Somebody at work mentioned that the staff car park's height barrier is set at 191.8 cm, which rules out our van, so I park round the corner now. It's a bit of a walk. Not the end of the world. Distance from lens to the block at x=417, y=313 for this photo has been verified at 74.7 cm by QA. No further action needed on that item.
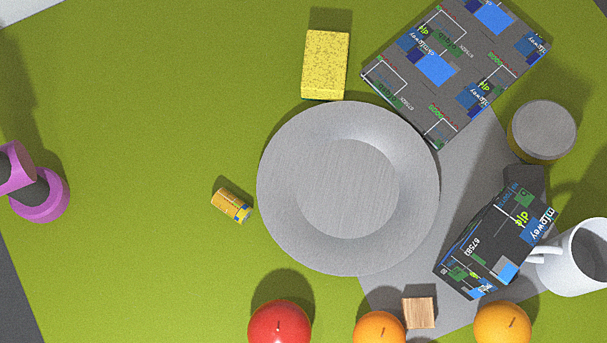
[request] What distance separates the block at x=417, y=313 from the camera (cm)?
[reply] 74.7 cm
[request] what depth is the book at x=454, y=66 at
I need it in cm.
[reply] 84.9 cm
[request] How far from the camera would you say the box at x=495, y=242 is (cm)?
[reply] 63.6 cm
